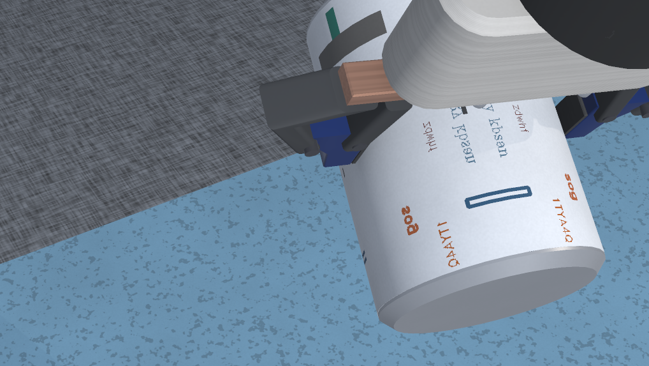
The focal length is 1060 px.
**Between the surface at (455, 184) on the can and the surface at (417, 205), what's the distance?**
Approximately 1.3 cm.

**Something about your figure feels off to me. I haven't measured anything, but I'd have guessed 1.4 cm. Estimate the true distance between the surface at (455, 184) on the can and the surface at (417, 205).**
Approximately 1.3 cm.

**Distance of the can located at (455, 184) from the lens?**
Approximately 31.4 cm.

